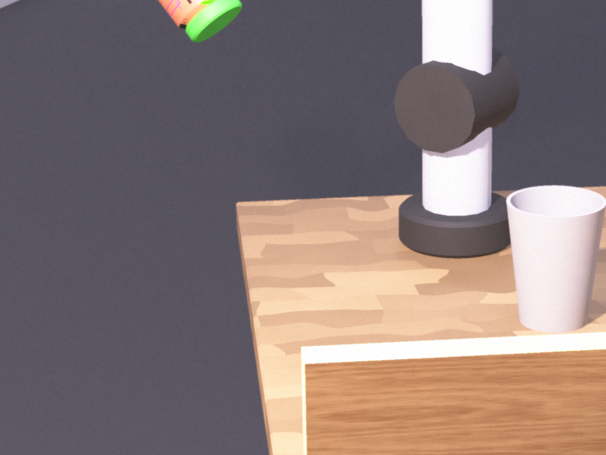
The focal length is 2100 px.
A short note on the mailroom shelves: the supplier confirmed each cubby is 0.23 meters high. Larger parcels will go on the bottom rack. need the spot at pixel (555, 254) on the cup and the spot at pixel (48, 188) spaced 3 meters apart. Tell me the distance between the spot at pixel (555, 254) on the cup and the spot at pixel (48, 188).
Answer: About 2.66 meters apart.
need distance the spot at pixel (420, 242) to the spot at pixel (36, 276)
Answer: Around 1.96 meters.
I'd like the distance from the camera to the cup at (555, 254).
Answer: 1.71 meters, roughly.
